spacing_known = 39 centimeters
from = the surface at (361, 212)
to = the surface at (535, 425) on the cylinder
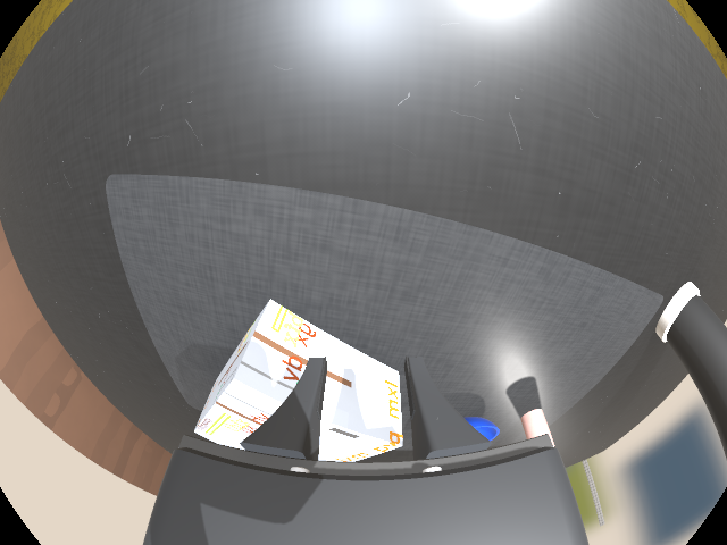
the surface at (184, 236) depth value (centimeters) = 17
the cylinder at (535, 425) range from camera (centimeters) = 29
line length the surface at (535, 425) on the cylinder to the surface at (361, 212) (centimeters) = 39
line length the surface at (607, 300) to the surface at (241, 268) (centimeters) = 35
